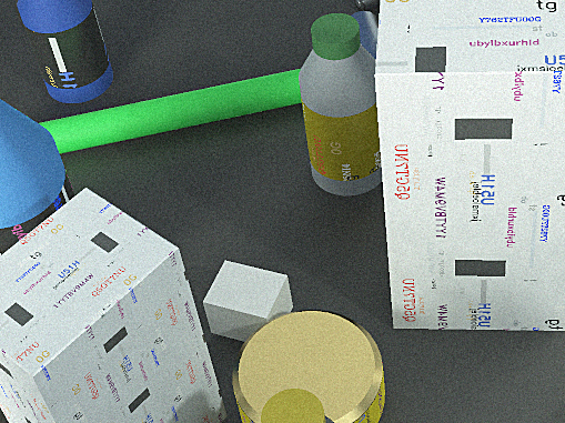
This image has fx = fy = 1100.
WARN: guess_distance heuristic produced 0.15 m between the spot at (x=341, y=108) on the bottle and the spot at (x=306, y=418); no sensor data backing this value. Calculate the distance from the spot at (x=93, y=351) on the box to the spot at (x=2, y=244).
Around 0.126 m.
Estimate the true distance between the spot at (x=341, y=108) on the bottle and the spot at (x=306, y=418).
Around 0.235 m.
